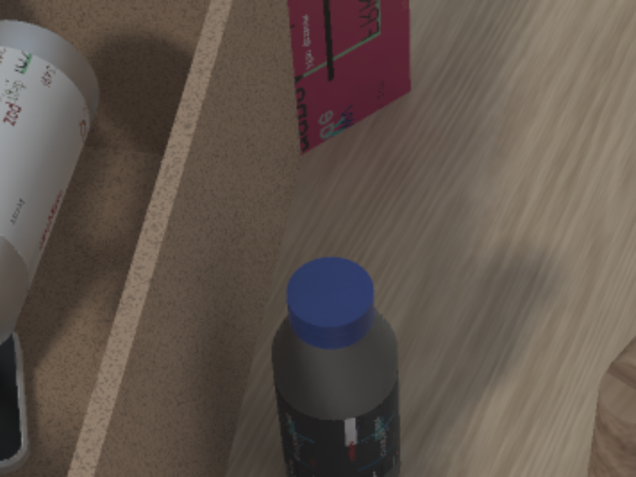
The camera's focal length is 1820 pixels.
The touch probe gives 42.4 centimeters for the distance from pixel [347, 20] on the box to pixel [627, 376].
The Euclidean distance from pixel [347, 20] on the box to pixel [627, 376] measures 42.4 centimeters.
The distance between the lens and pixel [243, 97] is 92.3 centimeters.
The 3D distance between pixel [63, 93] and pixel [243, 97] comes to 8.9 centimeters.
